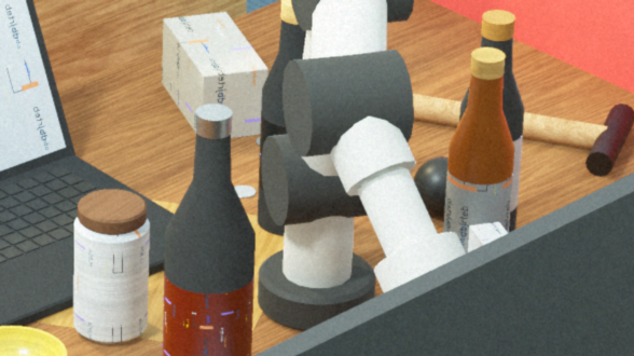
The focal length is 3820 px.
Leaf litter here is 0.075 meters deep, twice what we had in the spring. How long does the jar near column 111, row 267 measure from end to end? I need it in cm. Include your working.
Distance from the camera ≈ 338.4 cm
Edges: (110, 343), (112, 189)
Apparent size = √((112 - 110)² + (343 - 189)²) = 154 px
Physical size = distance from the camera · apparent size / focal length = 338.4 · 154 / 3820 = 13.6 cm
